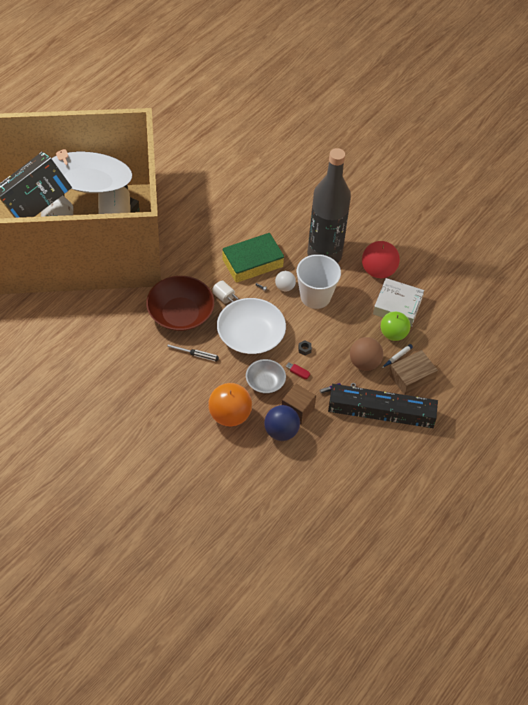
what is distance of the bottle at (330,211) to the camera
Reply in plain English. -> Its depth is about 2.34 meters.
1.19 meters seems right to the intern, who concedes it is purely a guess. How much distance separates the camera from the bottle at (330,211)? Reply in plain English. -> Close to 2.34 meters.
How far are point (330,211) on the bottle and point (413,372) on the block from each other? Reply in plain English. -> ~0.36 meters
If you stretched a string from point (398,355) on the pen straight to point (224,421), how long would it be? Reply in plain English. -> Somewhere around 0.39 meters.
